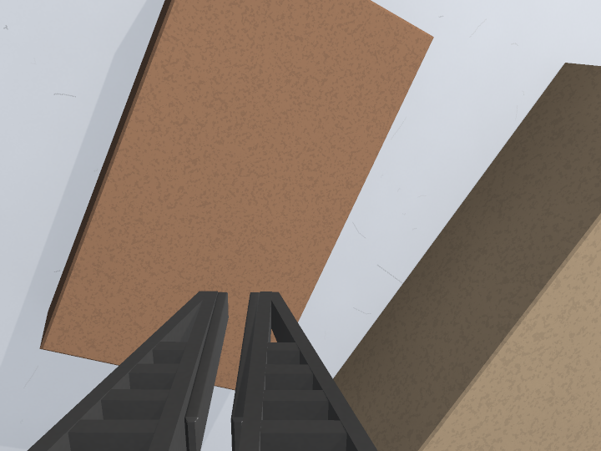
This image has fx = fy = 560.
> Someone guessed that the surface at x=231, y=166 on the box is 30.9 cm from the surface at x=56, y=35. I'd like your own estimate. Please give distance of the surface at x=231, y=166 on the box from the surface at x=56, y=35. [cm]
6.5 cm.
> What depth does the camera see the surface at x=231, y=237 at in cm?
17.9 cm.
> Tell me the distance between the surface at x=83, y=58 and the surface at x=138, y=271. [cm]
6.8 cm.
